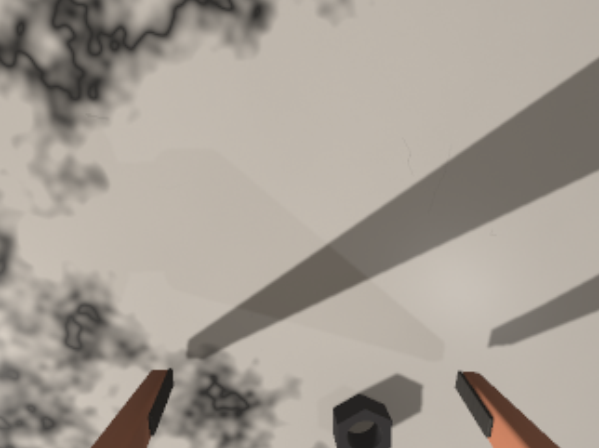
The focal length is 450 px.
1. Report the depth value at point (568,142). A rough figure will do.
Around 12 cm.
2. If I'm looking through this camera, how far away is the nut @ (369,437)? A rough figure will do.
Depth: 13 cm.
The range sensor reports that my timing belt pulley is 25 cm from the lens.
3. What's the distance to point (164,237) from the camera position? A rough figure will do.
Roughly 12 cm from the viewpoint.
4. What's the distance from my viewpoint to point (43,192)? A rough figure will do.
11 cm.
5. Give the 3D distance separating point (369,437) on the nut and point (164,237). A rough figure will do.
9 cm
